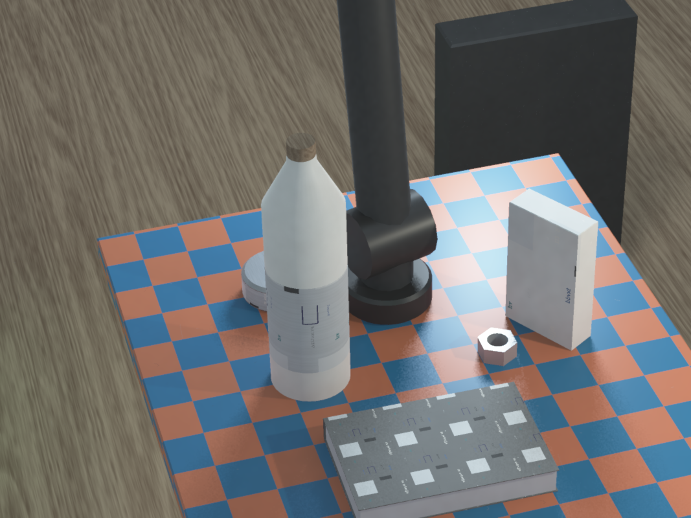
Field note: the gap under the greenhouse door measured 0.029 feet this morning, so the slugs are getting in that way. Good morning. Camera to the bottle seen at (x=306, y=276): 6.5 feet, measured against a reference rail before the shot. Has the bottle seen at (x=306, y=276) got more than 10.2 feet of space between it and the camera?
No
